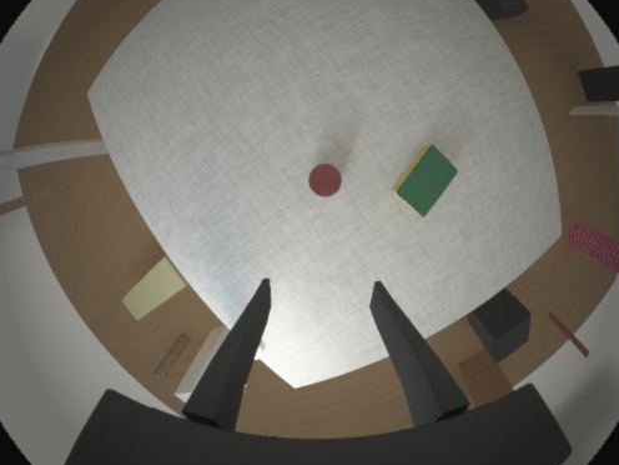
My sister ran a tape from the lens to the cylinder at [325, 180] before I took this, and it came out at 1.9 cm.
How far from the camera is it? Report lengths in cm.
About 36.2 cm, going by the photo. Is 1.9 cm a typo?
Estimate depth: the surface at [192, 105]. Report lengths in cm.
about 37 cm
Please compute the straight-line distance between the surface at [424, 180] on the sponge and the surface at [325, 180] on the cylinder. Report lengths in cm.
about 17.8 cm
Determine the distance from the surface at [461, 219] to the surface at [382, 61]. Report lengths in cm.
about 35.6 cm
